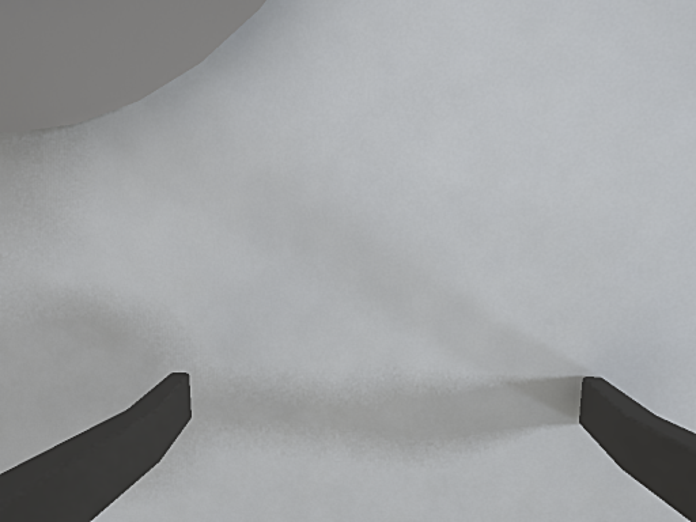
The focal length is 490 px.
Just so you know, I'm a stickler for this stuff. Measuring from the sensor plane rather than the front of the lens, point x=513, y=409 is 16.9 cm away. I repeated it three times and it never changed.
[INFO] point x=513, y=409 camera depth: 16.9 cm
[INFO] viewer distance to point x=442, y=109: 15.2 cm
